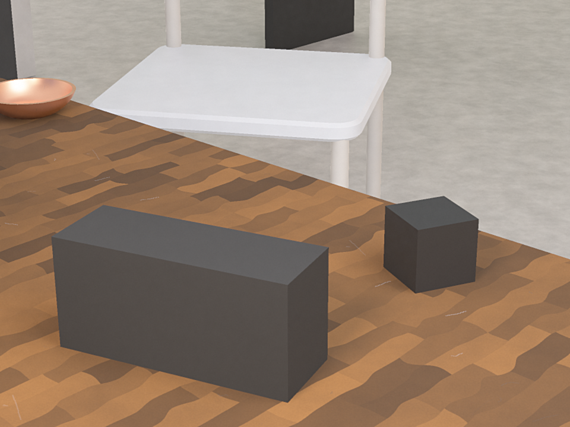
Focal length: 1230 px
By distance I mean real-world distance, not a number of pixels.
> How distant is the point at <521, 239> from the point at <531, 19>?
79.5 in
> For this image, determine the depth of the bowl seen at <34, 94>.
41.3 in
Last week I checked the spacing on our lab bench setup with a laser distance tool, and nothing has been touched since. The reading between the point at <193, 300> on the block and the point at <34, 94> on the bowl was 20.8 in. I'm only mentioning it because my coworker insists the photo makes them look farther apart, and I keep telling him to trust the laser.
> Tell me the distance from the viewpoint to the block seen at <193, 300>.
24.9 in
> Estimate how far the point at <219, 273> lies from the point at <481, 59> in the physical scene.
142.4 in
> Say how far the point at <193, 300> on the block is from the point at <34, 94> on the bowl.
20.8 in
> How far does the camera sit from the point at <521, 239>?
107.4 in
